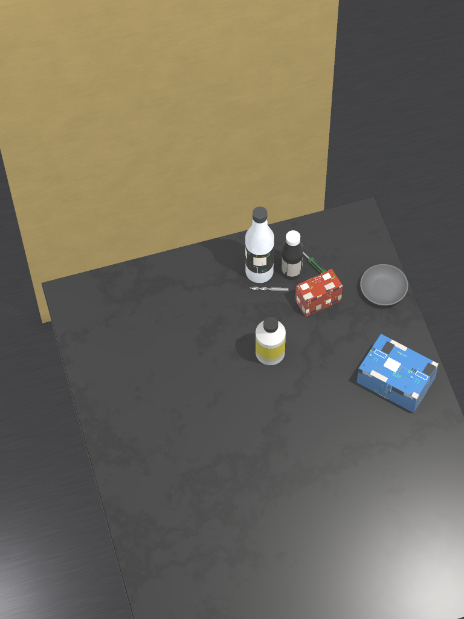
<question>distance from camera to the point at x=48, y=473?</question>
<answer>3.97 metres</answer>
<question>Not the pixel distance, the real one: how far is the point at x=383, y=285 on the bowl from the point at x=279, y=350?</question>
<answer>0.3 metres</answer>
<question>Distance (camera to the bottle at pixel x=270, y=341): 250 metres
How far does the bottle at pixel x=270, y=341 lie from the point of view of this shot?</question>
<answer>250 metres can't be right. It looks like about 3.2 metres.</answer>
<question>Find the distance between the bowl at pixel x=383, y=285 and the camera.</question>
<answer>3.37 metres</answer>
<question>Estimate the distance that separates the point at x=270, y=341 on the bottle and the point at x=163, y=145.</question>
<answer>0.68 metres</answer>
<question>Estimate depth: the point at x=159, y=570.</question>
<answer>3.06 metres</answer>
